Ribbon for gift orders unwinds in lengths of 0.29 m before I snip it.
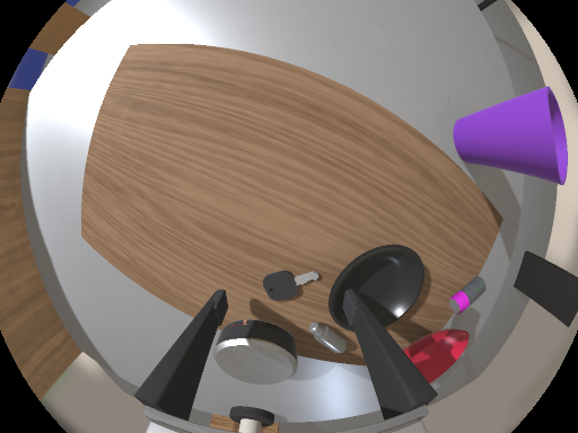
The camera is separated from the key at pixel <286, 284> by 0.158 m.
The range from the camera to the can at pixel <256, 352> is 0.139 m.
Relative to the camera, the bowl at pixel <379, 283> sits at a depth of 0.156 m.
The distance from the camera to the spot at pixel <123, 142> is 0.134 m.
